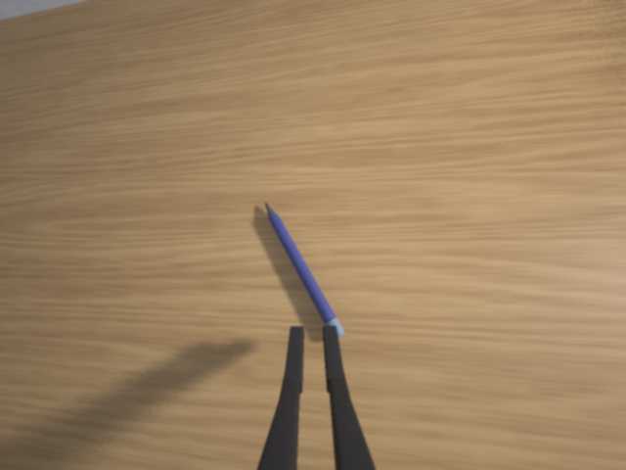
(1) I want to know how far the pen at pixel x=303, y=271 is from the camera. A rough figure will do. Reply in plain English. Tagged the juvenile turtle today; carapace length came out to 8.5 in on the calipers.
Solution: Estimated at 6 in.
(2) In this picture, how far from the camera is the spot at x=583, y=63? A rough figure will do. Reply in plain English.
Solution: Close to 8 in.
